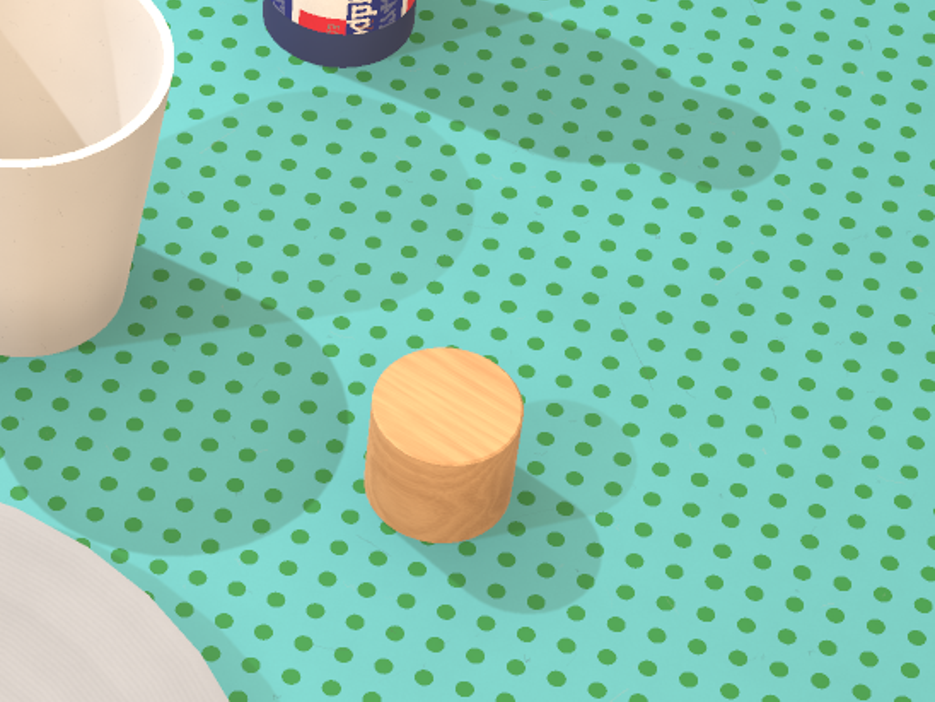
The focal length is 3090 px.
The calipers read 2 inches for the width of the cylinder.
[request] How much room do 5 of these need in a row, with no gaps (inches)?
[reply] That comes to 10 inches.
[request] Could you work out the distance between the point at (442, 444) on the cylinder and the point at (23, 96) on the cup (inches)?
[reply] Straight line: 8.4 inches.
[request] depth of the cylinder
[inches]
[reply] Depth: 41.4 inches.
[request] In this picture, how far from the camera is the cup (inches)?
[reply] 45 inches.
